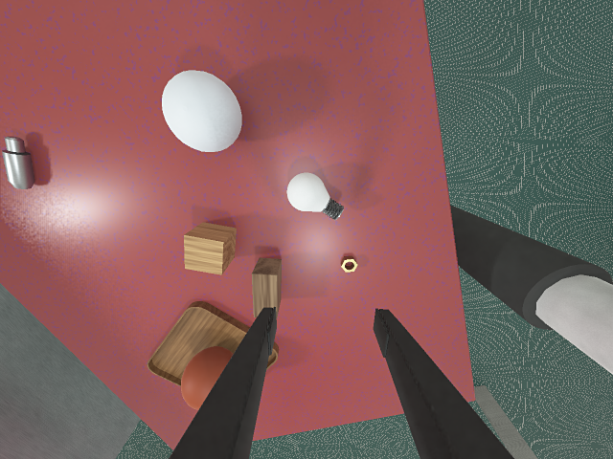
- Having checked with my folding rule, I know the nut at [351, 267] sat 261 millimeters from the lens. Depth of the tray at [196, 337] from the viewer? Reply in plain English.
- The camera is 312 millimeters from the tray at [196, 337].
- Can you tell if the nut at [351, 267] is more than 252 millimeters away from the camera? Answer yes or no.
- Yes.
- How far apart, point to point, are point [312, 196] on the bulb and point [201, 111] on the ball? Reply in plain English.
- I get 108 millimeters.
